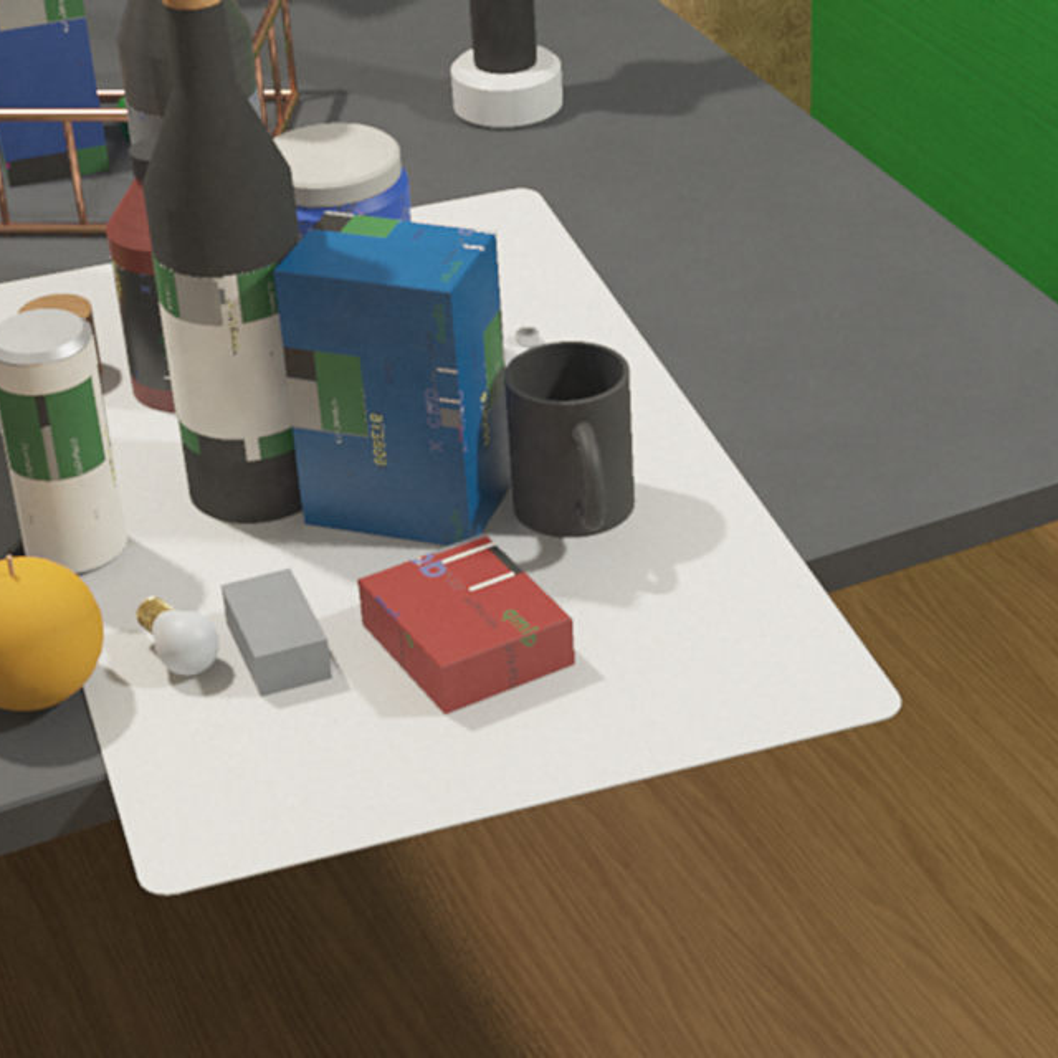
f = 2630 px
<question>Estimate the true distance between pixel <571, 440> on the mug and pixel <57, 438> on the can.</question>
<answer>0.26 m</answer>
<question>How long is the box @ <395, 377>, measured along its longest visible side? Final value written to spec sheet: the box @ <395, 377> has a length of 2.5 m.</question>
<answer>I think there's been a mix-up: it looks like 0.17 m, not 2.5 m.</answer>
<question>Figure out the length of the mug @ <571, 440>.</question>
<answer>0.11 m</answer>
